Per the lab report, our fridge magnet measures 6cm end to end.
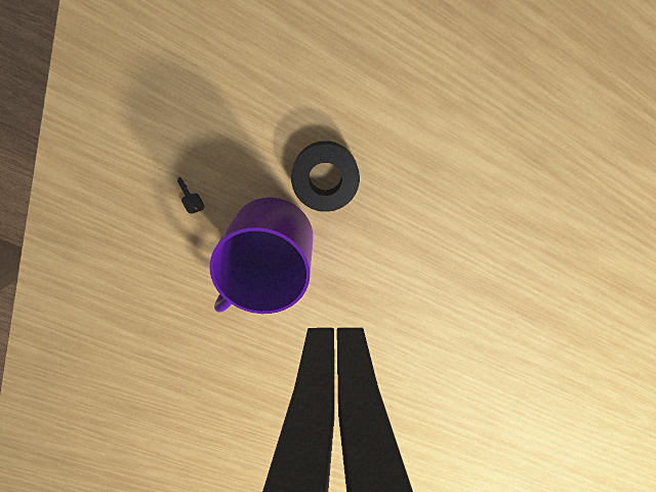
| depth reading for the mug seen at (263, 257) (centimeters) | 38.1 |
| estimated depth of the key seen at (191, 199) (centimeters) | 35.2 |
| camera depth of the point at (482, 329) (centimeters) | 43.2 |
